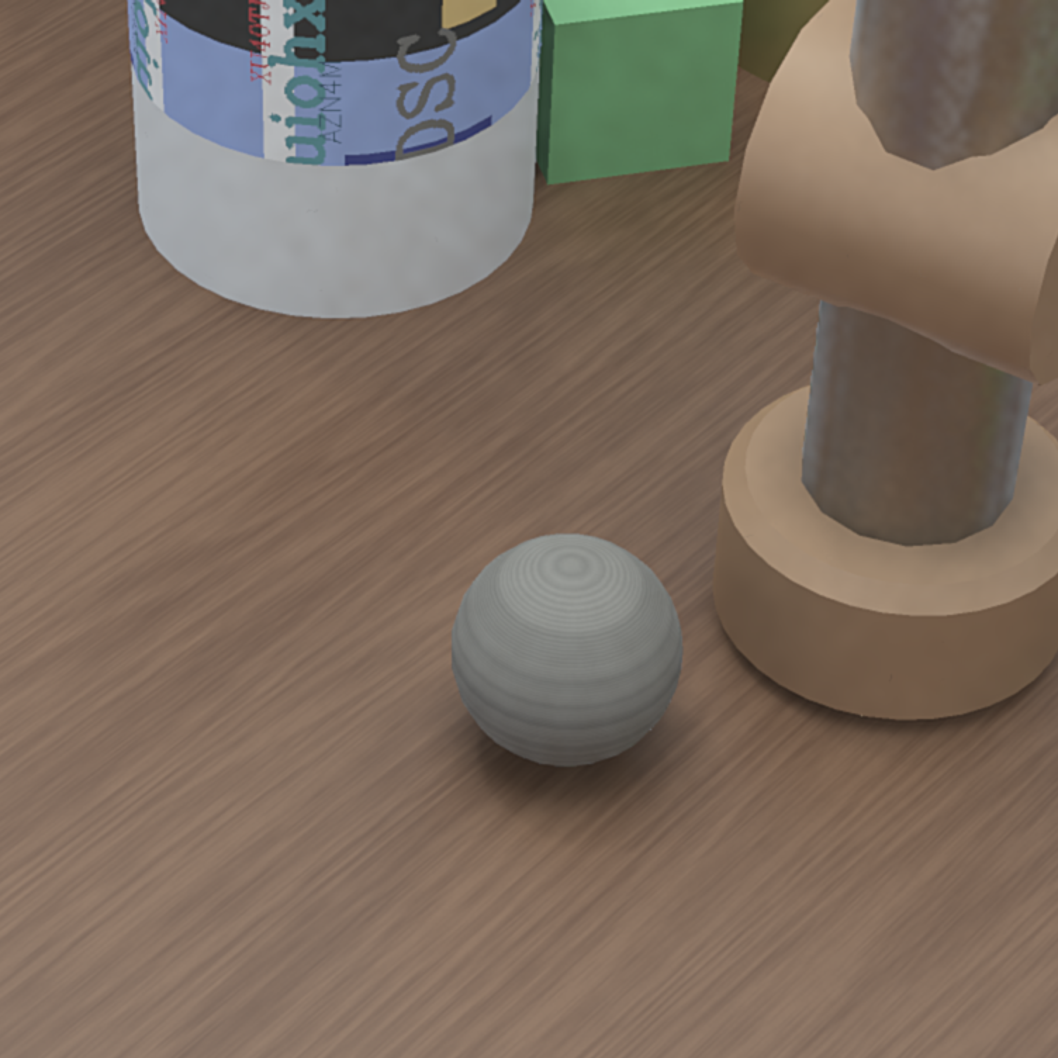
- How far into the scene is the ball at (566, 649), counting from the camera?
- approx. 61.8 centimeters
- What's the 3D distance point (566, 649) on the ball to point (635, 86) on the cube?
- approx. 19.4 centimeters
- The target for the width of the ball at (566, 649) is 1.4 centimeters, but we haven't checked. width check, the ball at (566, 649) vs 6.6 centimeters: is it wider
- nope
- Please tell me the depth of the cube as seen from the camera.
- approx. 76.6 centimeters
